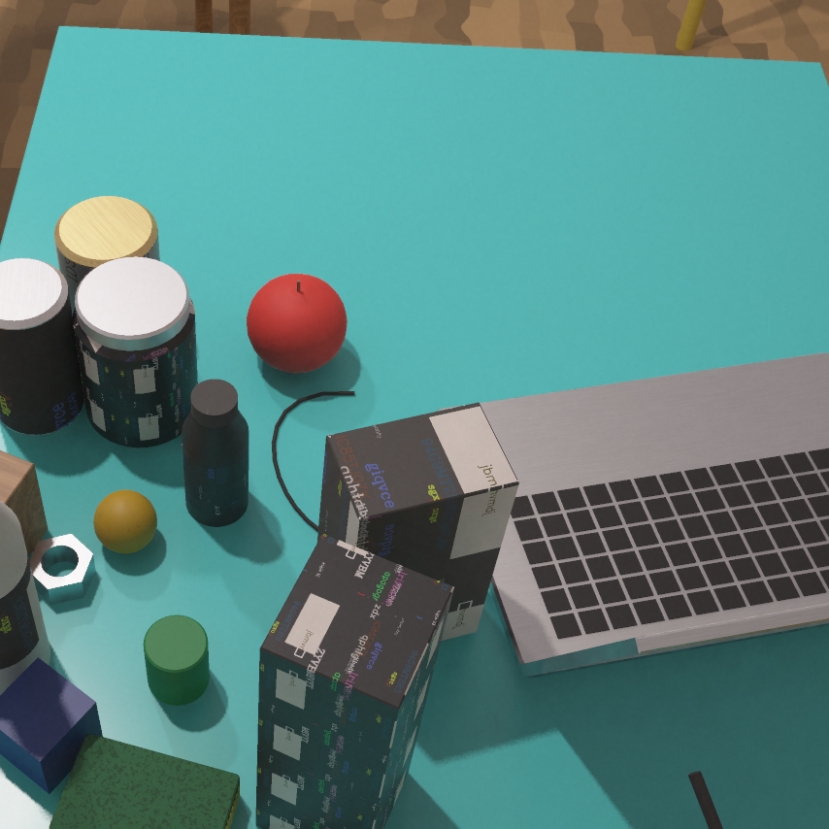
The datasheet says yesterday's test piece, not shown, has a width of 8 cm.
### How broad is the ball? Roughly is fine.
Just about 4 cm.

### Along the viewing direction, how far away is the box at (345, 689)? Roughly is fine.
Estimated at 58 cm.

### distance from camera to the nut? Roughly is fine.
About 86 cm from the camera.

